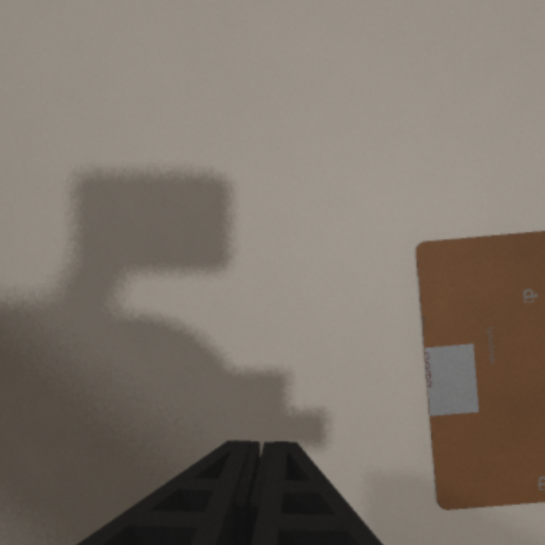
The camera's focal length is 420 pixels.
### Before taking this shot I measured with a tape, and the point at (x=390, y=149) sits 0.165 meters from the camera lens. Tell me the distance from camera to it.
0.165 meters.

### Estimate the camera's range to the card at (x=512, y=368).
0.169 meters.

